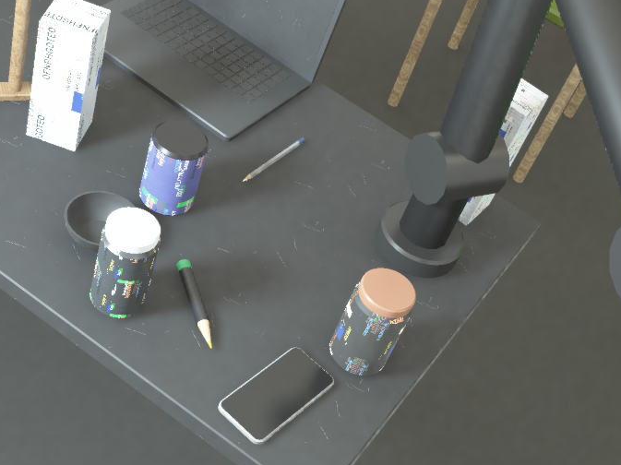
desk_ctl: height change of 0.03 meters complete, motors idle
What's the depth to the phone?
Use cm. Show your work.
Actual size ~ 6.9 cm
Edges: (258, 372), (294, 416)
Size in the image = sqrt((294 - 258)**2 + (416 - 372)**2) = 57 px
Focal length ~ 1090 px
Depth = focal length * actual size / size in the image = 1090 * 6.9 / 57 = 131.9 cm
